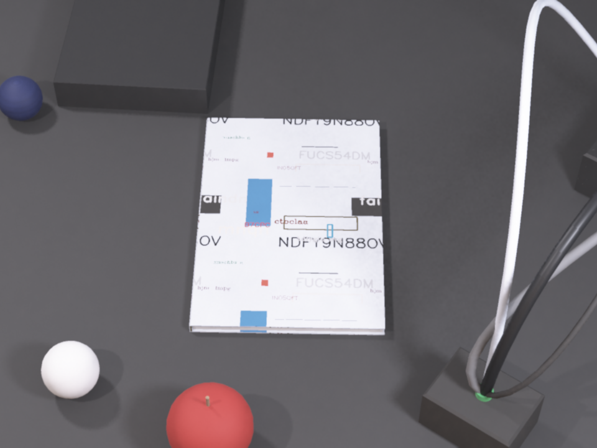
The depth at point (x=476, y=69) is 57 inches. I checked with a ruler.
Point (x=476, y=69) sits 57 inches from the camera.
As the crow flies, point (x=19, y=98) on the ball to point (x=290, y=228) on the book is 13 inches.
